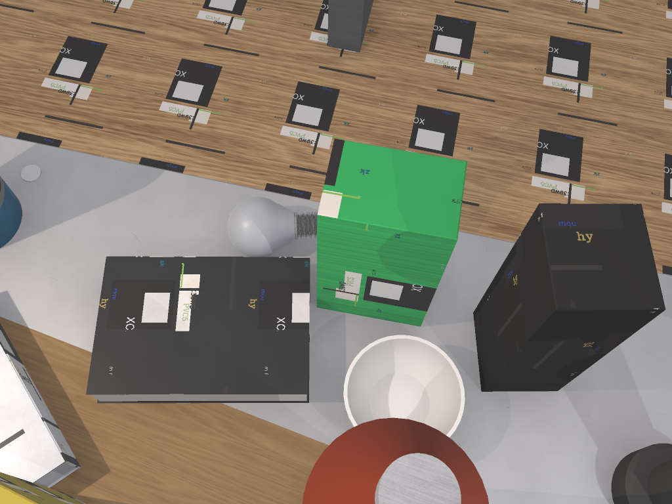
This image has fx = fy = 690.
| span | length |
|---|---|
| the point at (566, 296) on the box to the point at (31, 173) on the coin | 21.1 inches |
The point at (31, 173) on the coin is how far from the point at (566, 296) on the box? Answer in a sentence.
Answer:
You said it's 21.1 inches.
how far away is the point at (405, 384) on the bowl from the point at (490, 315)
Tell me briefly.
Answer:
3.9 inches
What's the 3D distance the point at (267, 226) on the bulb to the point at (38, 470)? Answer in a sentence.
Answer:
It comes to 10.7 inches.
